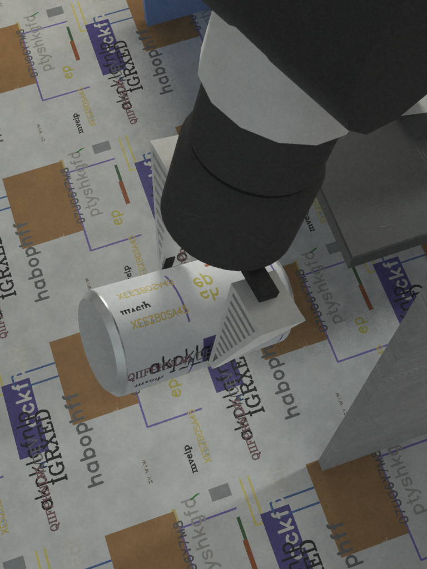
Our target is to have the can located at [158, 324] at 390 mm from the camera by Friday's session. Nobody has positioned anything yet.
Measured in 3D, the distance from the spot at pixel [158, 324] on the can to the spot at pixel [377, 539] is 1110 mm.
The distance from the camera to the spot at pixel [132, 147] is 1754 mm.
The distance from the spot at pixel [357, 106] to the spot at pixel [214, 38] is 75 mm.
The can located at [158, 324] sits 476 mm from the camera.
